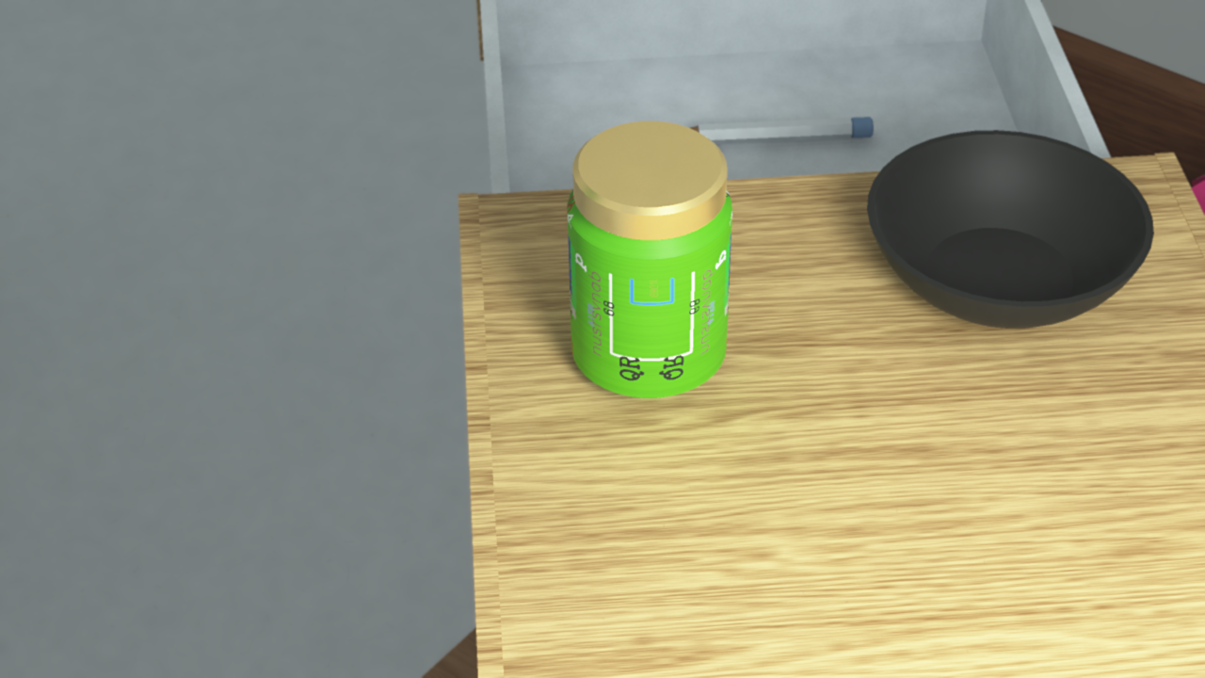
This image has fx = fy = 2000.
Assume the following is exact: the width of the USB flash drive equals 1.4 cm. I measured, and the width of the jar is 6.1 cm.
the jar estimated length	10.8 cm
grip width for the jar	6.1 cm
